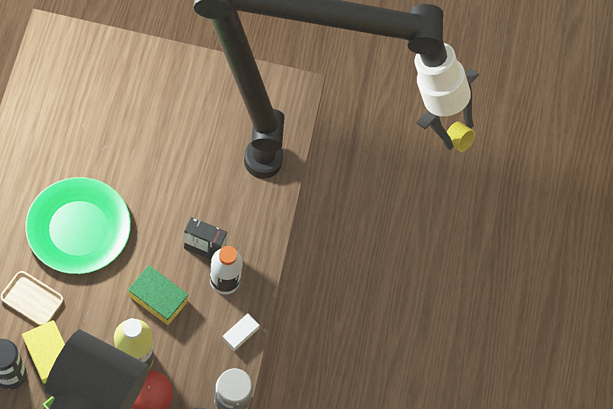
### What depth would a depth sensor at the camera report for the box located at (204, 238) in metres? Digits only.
2.17

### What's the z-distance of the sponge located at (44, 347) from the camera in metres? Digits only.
2.14

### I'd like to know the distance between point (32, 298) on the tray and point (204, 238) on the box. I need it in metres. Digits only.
0.32

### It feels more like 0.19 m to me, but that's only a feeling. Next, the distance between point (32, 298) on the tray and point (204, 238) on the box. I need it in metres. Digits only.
0.32

